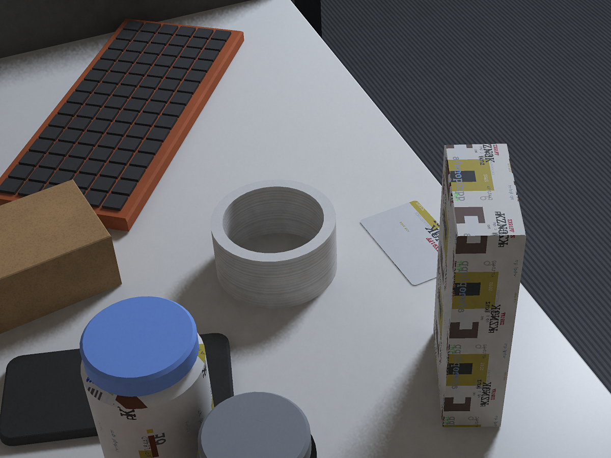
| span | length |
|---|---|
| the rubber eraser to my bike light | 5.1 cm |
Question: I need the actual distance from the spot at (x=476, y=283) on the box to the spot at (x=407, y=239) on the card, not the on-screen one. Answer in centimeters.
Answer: 22.7

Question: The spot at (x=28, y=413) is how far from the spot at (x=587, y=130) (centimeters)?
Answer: 180

